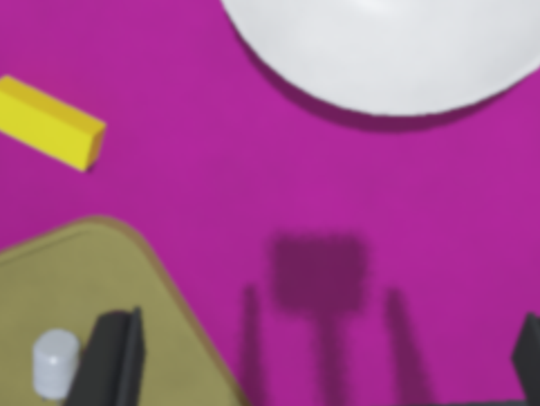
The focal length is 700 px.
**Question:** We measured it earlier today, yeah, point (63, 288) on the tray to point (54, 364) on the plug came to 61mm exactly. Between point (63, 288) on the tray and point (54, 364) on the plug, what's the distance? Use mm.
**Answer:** 61mm

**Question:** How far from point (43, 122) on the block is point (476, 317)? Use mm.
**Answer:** Approximately 319mm

